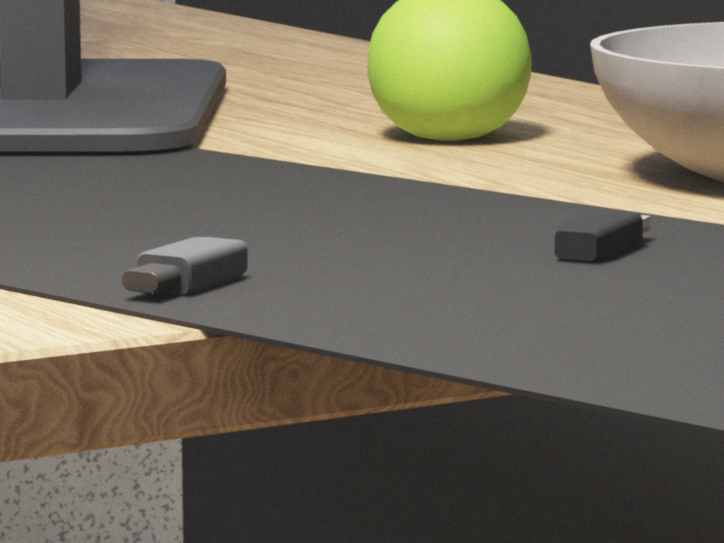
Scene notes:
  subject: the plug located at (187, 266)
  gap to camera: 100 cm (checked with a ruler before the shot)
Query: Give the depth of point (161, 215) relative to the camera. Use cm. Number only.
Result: 116
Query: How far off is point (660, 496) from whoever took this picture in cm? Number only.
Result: 190.1
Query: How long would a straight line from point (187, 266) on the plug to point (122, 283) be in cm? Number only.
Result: 2.2
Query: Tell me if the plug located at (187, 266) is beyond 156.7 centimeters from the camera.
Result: Nope
